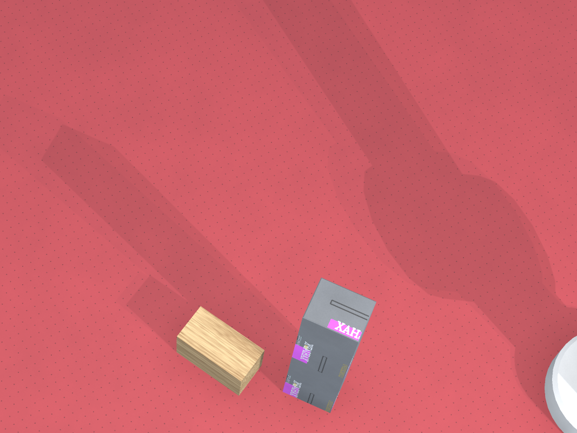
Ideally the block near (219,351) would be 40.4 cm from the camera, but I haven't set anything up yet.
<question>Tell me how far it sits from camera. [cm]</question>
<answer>around 117.7 cm</answer>
